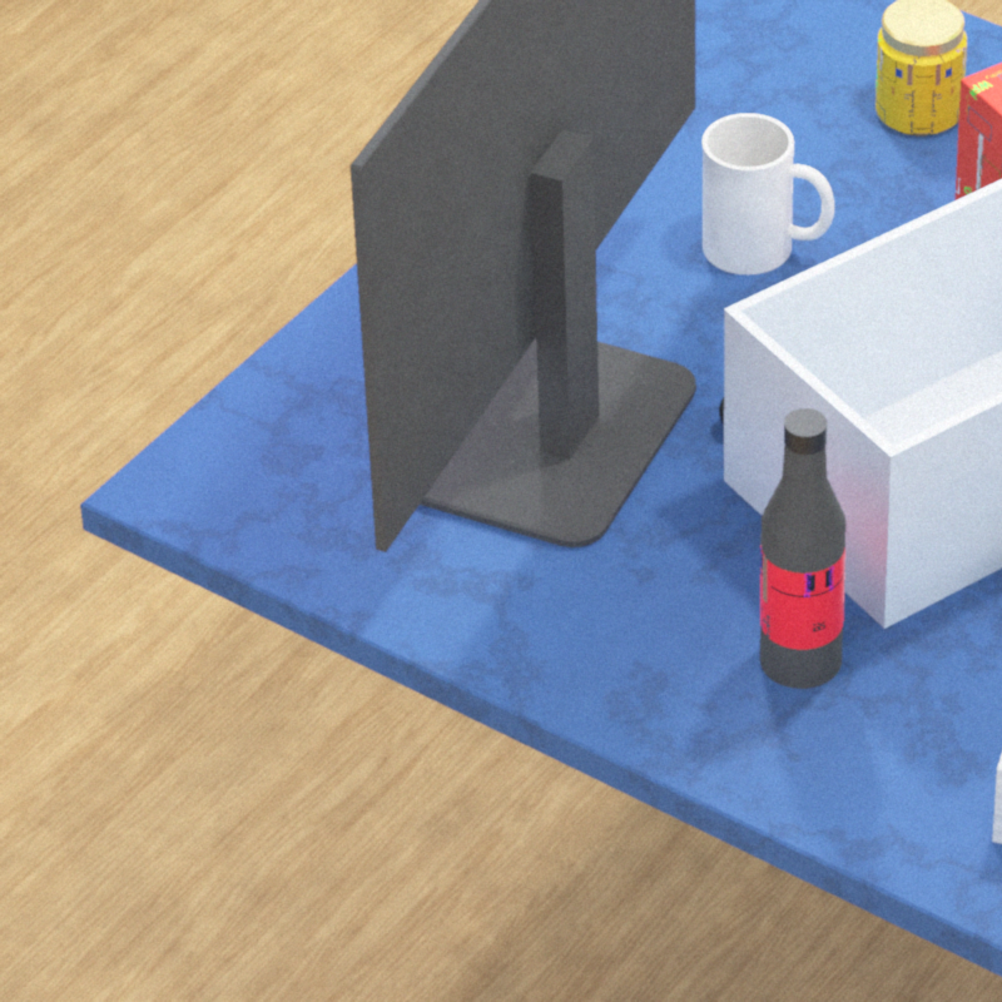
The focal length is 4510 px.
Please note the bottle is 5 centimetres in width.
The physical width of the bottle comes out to 5 centimetres.
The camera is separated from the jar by 311 centimetres.
